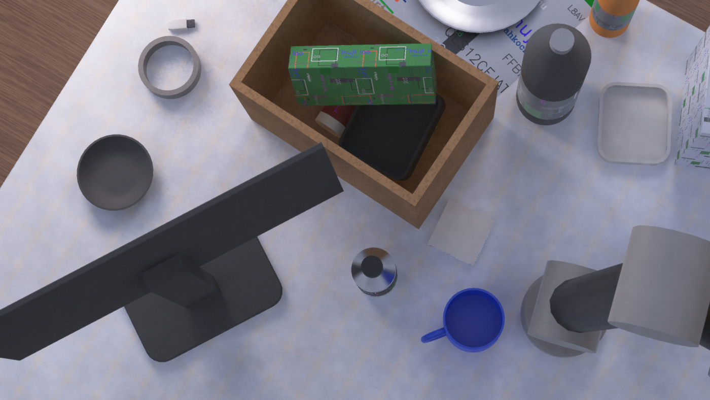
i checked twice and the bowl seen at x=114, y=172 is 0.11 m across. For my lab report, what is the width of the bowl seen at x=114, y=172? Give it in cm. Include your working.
Real size ≈ 11.0 cm, as given
There's nothing to calculate: the width is 11.0 cm.
